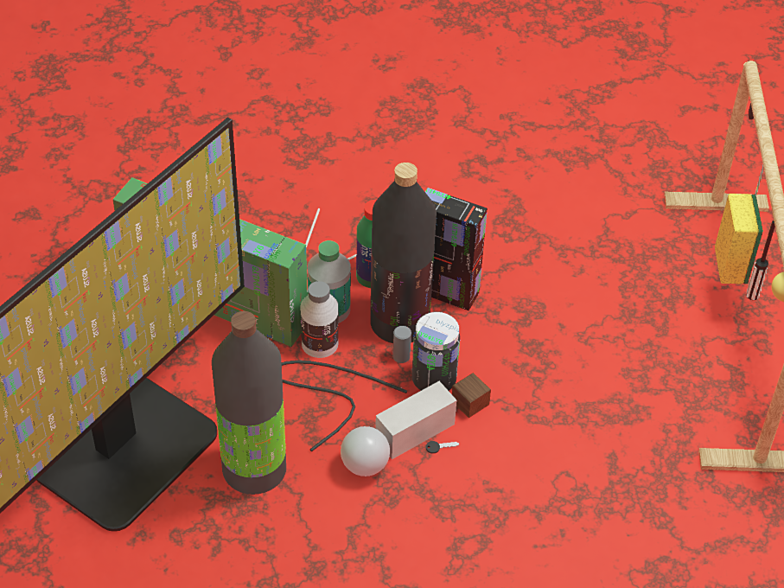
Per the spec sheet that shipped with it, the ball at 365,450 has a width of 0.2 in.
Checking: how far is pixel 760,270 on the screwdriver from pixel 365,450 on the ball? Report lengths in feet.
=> Approx. 2 feet.
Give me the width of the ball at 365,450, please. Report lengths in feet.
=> Roughly 0.2 feet. The 0.2 in figure must have the wrong number or unit.
